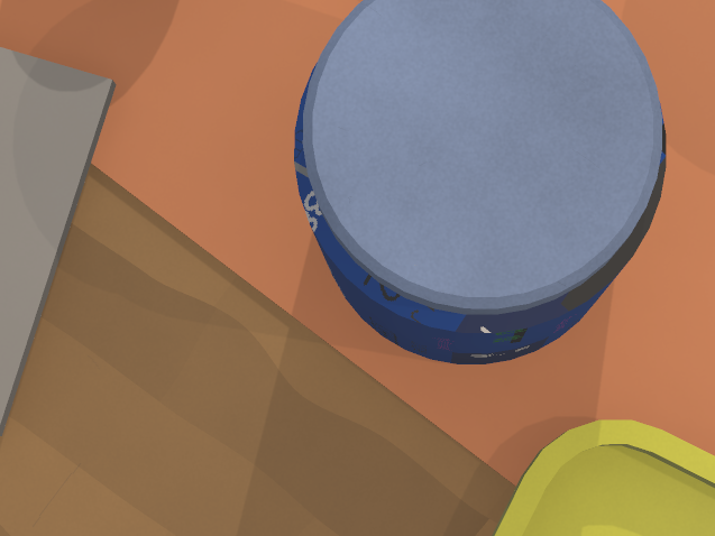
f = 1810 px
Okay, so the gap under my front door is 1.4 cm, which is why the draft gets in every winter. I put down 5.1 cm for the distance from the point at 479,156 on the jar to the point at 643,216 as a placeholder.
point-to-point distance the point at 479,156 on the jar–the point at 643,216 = 3.9 cm
